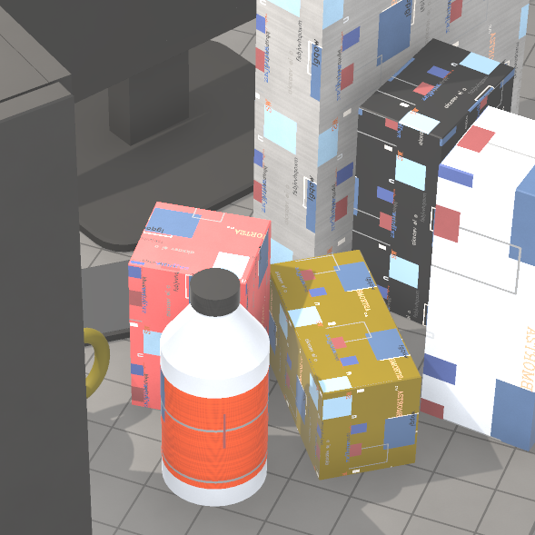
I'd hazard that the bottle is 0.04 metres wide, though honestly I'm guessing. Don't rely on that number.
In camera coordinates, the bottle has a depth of 1.52 metres.
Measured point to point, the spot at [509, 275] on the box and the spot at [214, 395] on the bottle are 0.19 metres apart.
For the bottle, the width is 0.07 metres.
